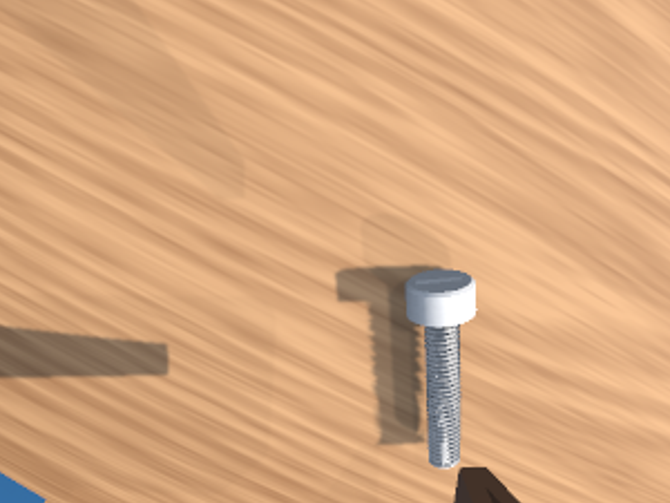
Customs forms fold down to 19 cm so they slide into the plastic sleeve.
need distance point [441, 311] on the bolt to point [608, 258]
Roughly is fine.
3 cm
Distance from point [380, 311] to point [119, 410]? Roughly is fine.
5 cm
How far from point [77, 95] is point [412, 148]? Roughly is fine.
5 cm
